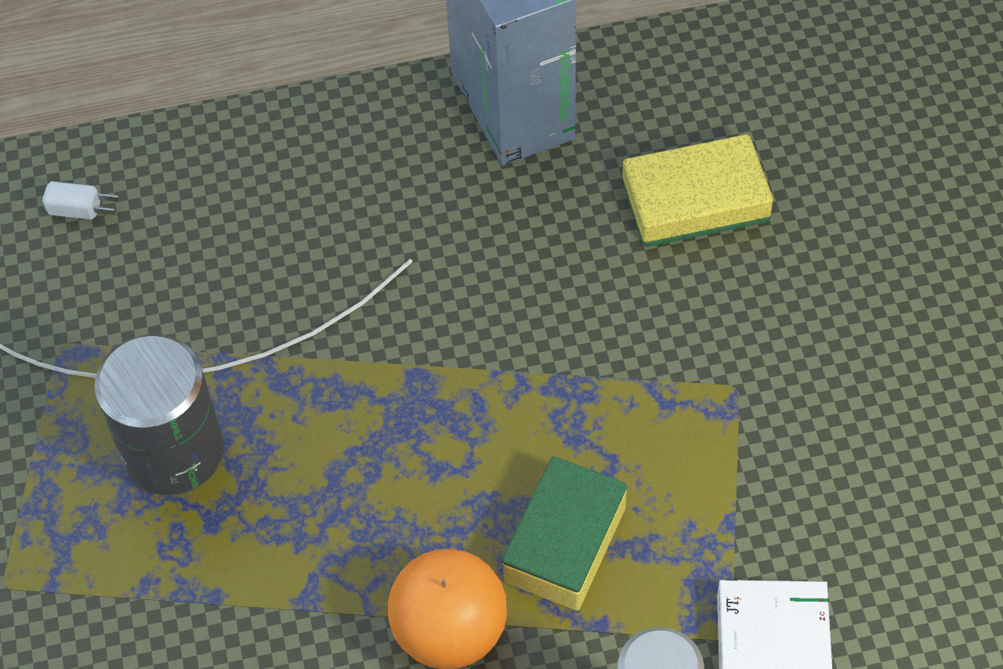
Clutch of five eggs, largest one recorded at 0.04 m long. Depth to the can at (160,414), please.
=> ~1.35 m
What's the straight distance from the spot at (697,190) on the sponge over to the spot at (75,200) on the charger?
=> ~0.48 m
